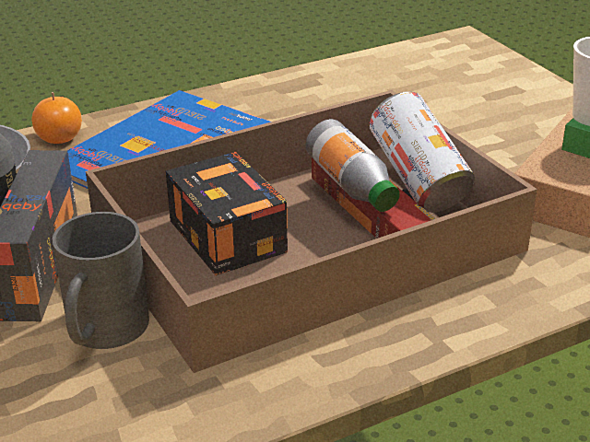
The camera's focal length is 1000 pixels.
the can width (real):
6.5 centimeters.
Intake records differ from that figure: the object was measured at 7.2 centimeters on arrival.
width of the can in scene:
7.2 centimeters.
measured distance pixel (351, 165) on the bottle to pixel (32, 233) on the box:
35.9 centimeters.
